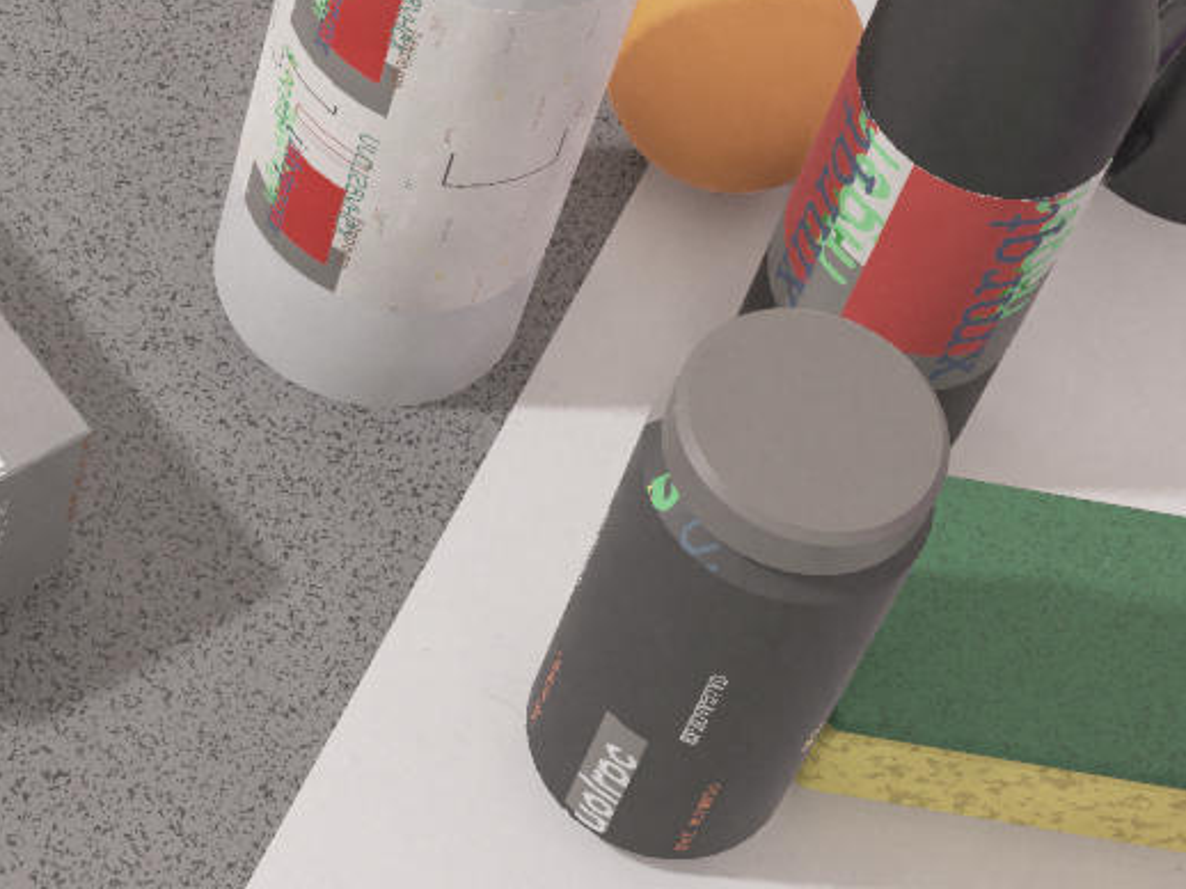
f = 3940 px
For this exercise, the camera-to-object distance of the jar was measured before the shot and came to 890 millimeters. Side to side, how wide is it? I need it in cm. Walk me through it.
Depth: about 89.0 cm (from the question)
Endpoints: (603, 523), (867, 645)
Apparent span = sqrt((867 - 603)^2 + (645 - 523)^2) = 291 px
Physical span = depth * apparent span / focal length = 89.0 * 291 / 3940 = 6.6 cm
